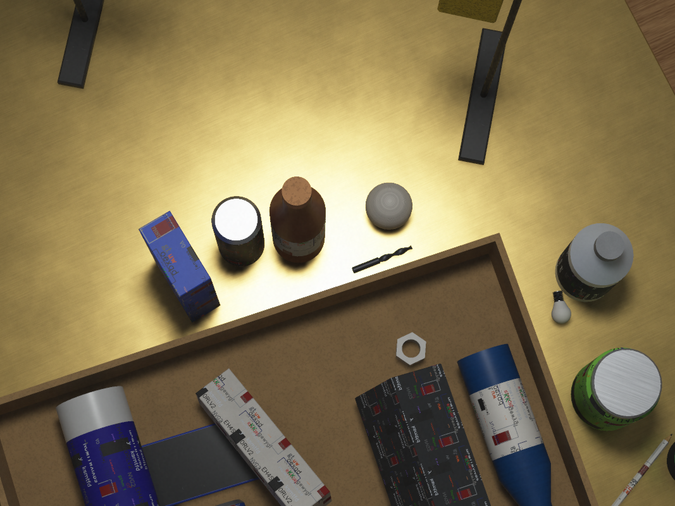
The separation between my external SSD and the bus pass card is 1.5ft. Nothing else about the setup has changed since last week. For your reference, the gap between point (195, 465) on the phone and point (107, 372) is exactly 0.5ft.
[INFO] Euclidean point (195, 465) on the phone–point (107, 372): 0.5ft
